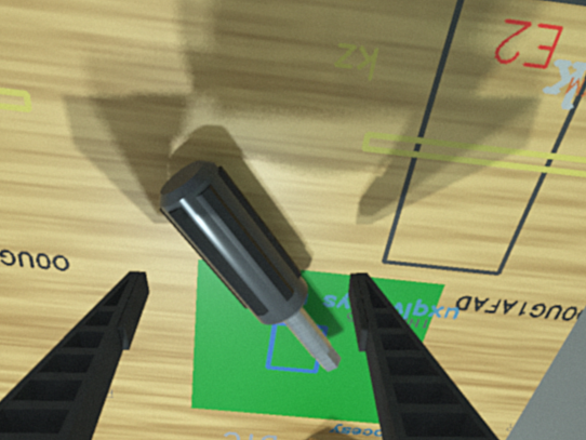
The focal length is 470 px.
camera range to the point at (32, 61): 15.1 cm
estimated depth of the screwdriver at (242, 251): 16.2 cm
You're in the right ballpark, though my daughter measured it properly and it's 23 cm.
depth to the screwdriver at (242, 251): 23 cm
